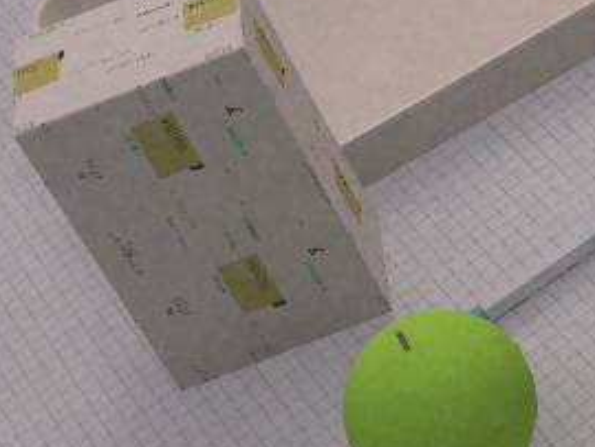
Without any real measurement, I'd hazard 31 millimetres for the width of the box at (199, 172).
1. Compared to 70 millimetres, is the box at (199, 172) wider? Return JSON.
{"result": true}
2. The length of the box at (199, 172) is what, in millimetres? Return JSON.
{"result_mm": 172}
